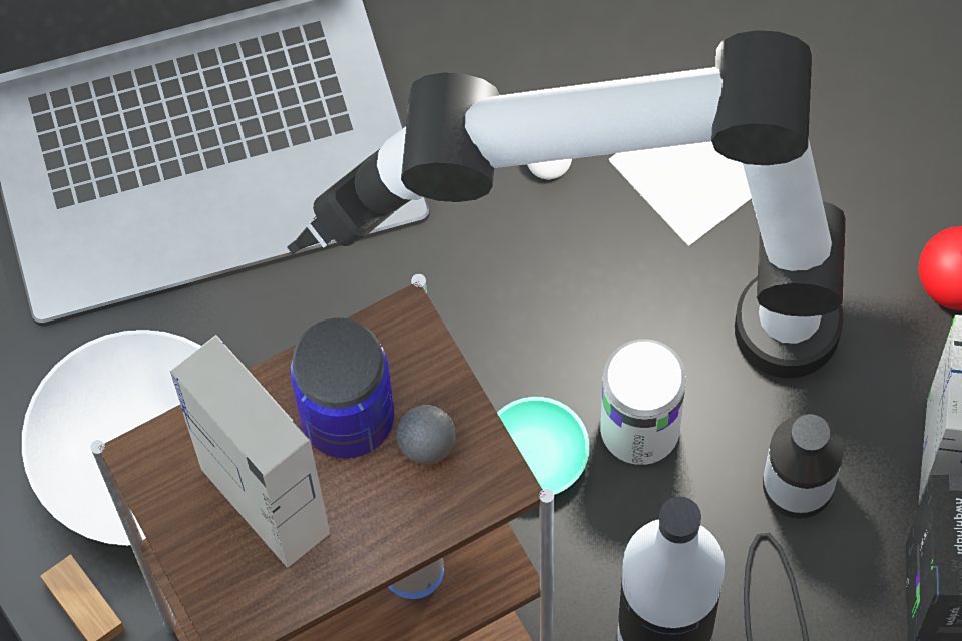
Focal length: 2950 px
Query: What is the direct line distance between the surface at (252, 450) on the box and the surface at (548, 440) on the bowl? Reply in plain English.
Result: ~0.68 m
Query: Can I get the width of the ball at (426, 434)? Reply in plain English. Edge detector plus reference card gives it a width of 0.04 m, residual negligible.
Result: 0.04 m
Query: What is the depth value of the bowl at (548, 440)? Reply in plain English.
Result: That's 2.49 m.
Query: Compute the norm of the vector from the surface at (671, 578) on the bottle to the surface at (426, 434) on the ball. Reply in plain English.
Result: It comes to 0.31 m.
